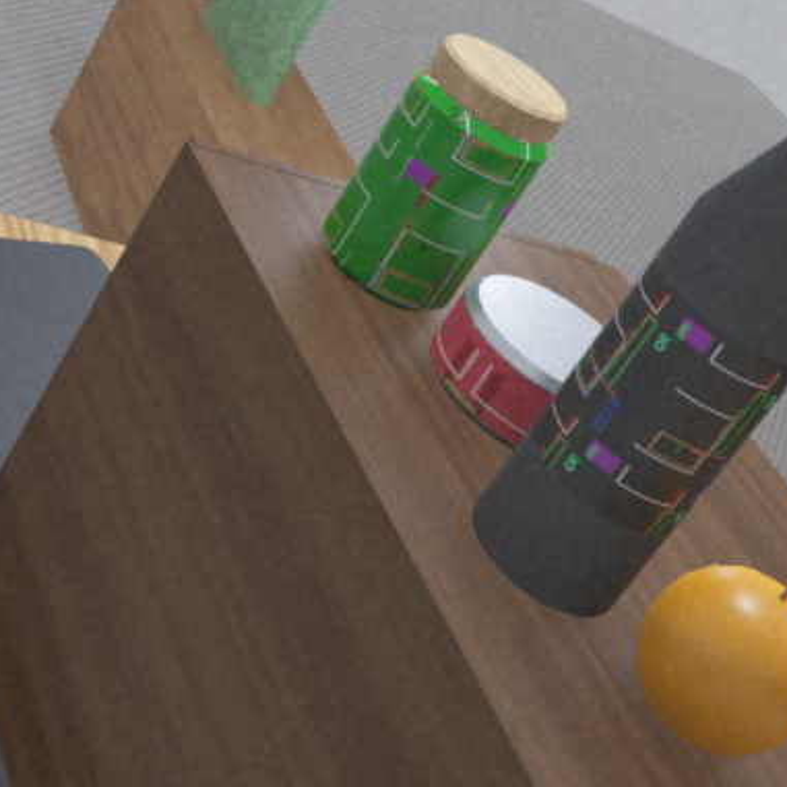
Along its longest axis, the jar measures 113 mm.
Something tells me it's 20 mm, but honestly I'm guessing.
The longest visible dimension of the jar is 113 mm.
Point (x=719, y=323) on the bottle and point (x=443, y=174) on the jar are 169 mm apart.
